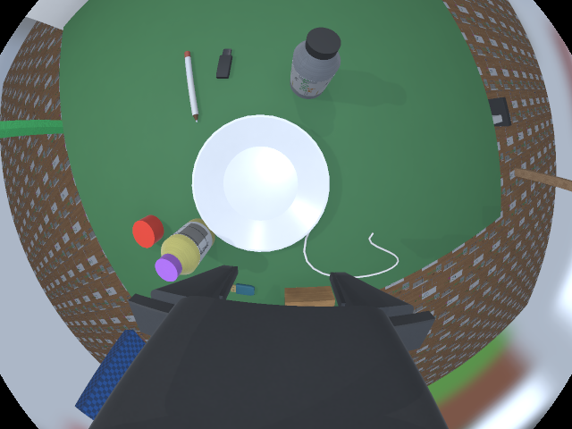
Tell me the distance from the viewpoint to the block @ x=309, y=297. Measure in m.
The block @ x=309, y=297 sits about 0.3m away.
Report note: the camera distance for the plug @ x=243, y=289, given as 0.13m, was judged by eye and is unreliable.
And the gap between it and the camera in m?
Roughly 0.32m from the viewpoint.
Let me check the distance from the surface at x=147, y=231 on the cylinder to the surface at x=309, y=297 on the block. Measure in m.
My estimate is 0.27m.
